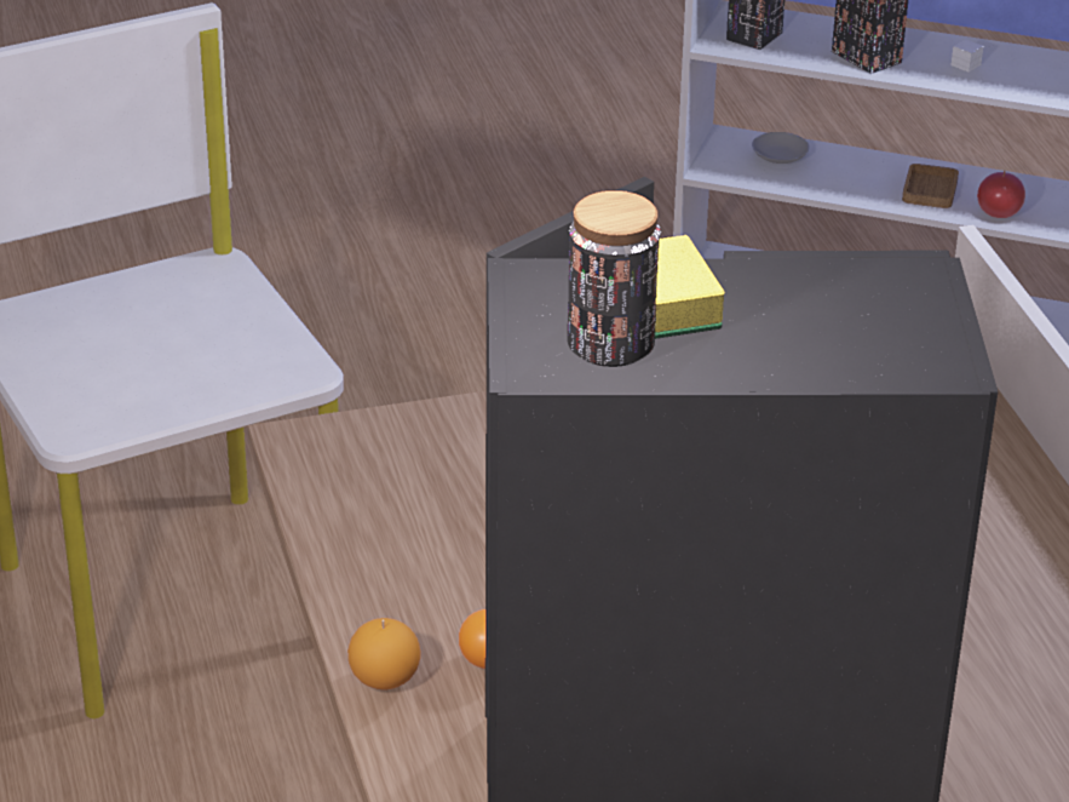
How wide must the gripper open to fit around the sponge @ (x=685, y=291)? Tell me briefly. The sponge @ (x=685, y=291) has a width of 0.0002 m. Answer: I think there's been a mix-up: it looks like 0.06 m, not 0.0002 m.
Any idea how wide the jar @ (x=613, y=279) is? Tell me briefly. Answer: Probably around 0.08 m.
